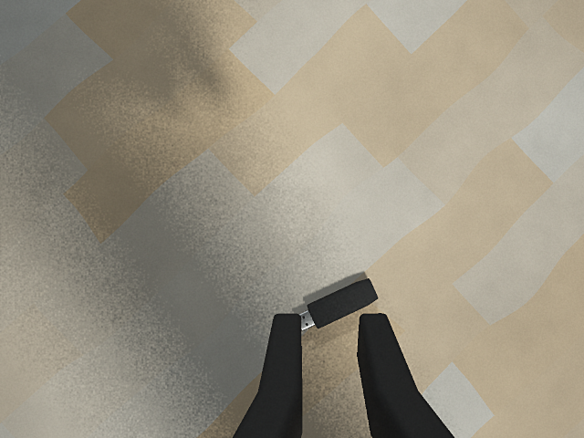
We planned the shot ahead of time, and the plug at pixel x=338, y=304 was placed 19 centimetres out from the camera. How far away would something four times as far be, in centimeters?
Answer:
76 centimetres.
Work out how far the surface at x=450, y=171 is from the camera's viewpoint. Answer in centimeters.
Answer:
20 centimetres.
